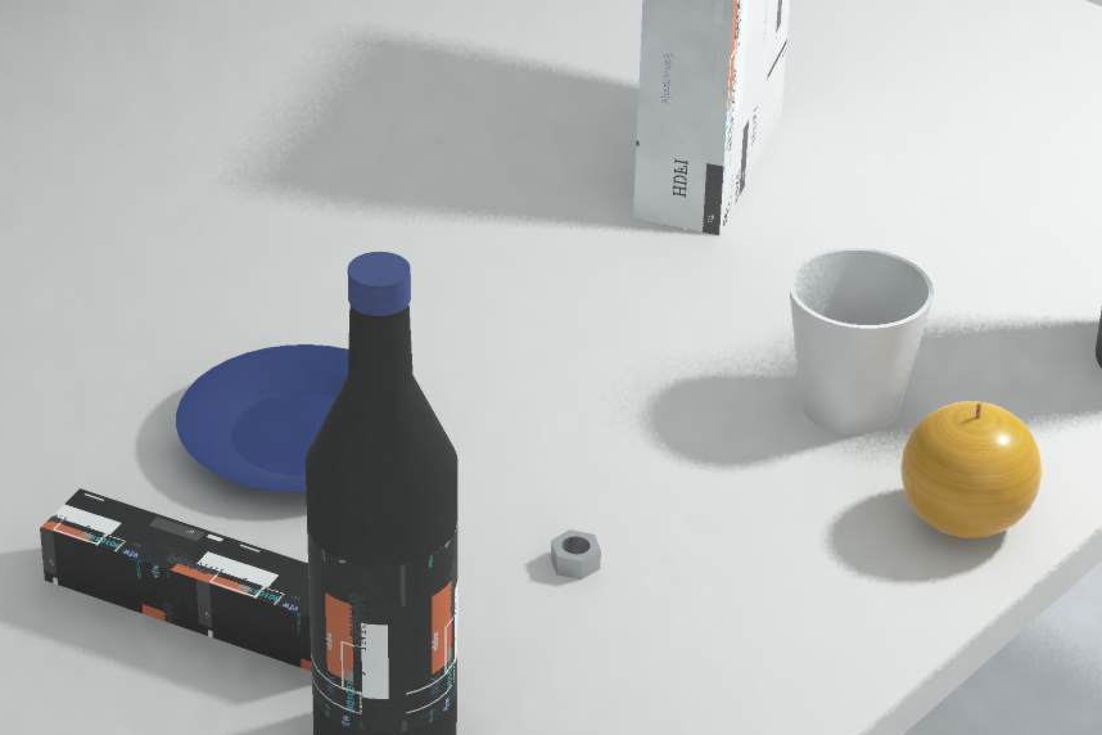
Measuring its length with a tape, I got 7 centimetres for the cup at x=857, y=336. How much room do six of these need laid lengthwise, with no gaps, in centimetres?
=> 42 centimetres
